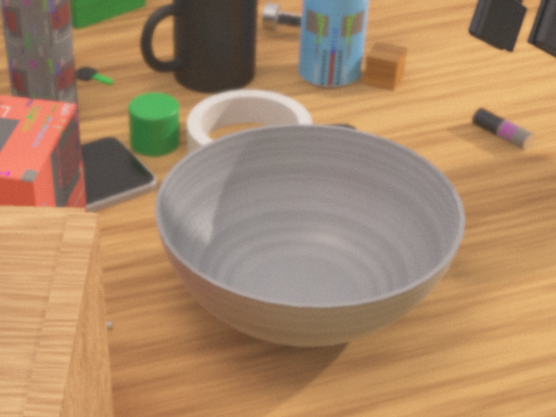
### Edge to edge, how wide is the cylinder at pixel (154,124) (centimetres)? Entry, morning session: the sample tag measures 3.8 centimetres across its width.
4 centimetres

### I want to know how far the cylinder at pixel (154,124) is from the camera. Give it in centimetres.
86 centimetres

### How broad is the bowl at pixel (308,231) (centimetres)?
19 centimetres

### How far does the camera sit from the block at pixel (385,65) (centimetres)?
93 centimetres

